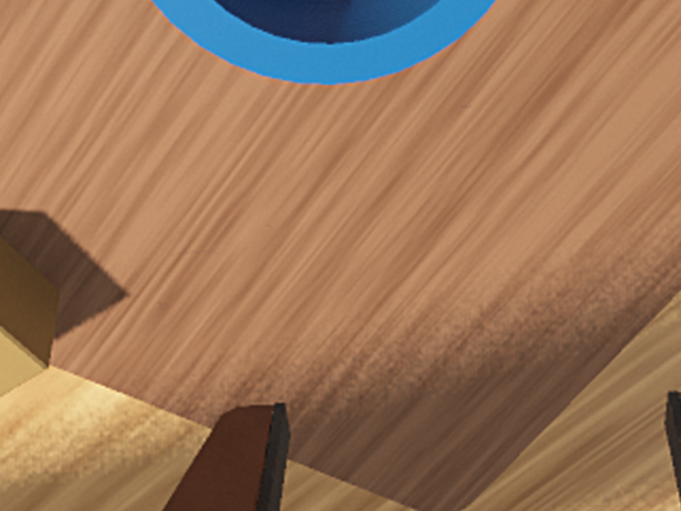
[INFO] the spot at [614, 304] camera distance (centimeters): 40.2
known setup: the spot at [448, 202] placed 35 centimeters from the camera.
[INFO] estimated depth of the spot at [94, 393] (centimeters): 37.9
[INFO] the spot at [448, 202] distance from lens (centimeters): 35
